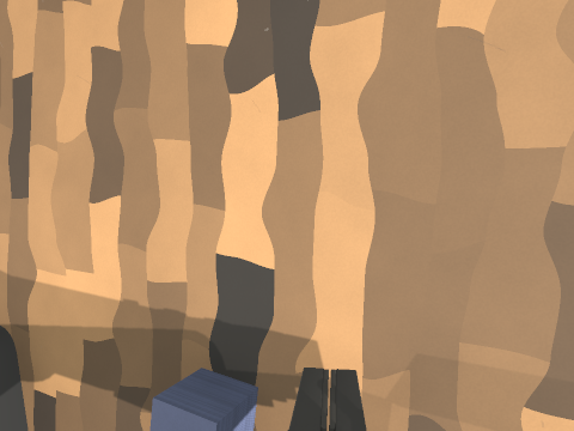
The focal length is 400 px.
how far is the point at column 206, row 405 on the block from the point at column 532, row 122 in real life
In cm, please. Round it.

15cm

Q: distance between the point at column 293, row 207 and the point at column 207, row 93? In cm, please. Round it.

6cm

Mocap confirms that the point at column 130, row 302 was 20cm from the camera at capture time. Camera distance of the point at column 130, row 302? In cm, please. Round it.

20cm

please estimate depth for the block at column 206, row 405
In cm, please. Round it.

15cm

